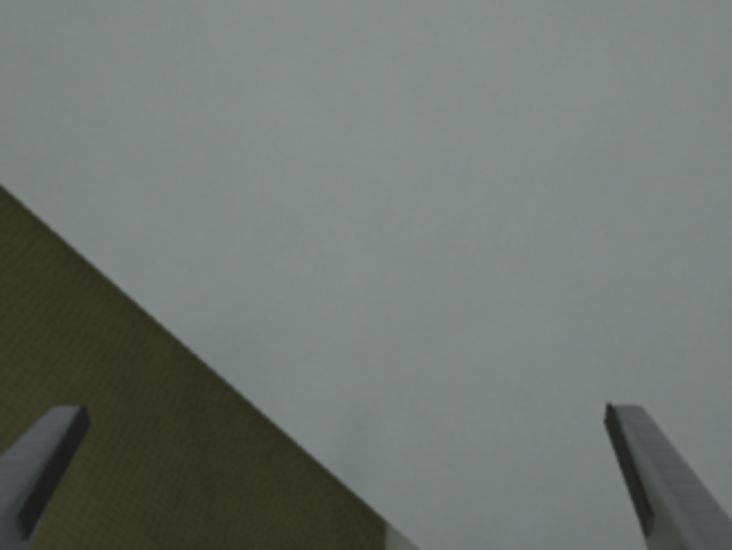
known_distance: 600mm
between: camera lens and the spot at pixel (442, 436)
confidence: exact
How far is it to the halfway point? 300mm.
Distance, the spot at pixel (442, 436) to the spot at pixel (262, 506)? 731mm.
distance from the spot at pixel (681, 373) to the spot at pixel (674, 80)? 231mm.
